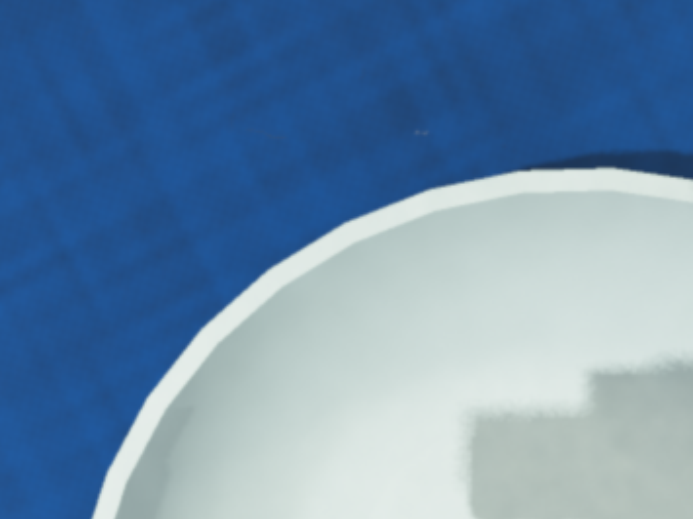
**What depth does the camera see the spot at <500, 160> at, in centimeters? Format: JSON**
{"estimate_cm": 17.9}

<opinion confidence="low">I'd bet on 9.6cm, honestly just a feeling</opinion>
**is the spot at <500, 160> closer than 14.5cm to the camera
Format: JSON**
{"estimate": false}

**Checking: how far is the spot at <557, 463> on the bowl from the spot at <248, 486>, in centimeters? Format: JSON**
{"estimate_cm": 5.7}

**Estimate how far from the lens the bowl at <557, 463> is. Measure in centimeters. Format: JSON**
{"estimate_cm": 17.8}

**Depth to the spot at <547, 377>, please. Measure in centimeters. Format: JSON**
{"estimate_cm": 17.7}

